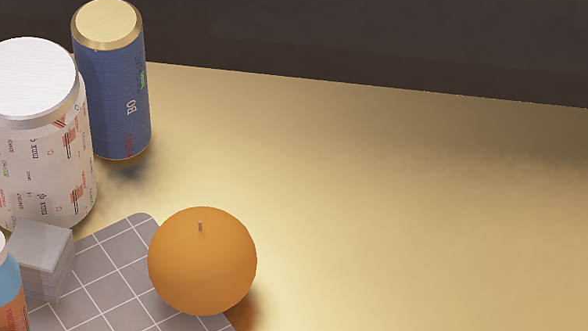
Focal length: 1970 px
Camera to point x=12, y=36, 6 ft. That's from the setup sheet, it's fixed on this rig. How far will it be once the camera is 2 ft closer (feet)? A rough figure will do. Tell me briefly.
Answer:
Going by the figure you gave, it's 4 ft.
